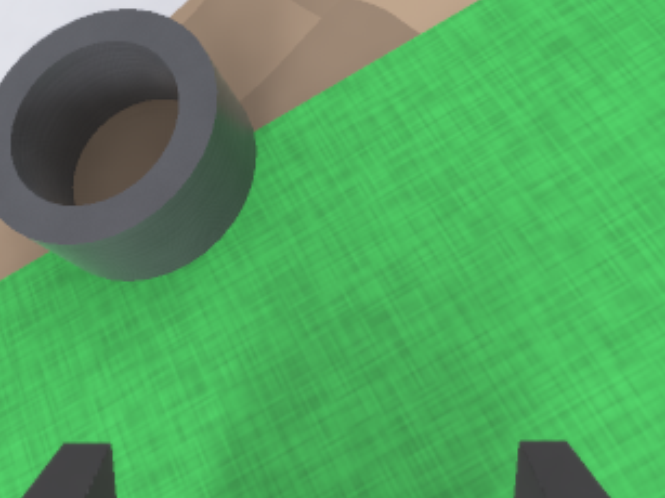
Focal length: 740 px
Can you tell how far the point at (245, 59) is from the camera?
35.4 centimeters
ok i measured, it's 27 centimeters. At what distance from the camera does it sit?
27 centimeters
